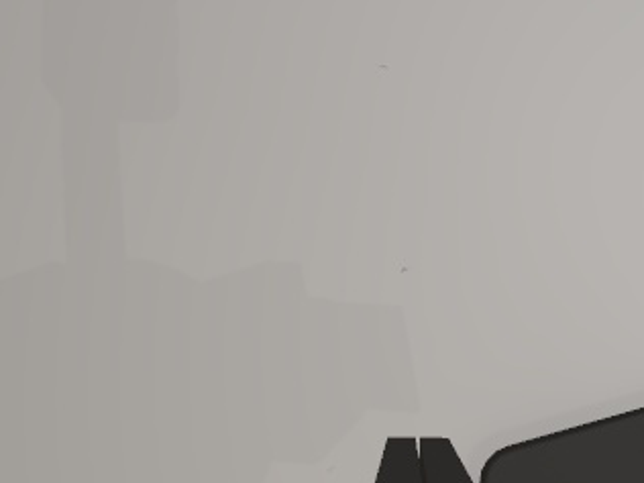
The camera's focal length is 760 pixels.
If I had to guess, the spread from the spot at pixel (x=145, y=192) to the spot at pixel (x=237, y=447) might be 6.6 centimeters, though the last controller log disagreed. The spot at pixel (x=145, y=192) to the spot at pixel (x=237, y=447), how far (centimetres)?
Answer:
8.5 centimeters
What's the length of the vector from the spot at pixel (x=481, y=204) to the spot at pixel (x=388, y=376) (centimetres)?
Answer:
5.5 centimeters
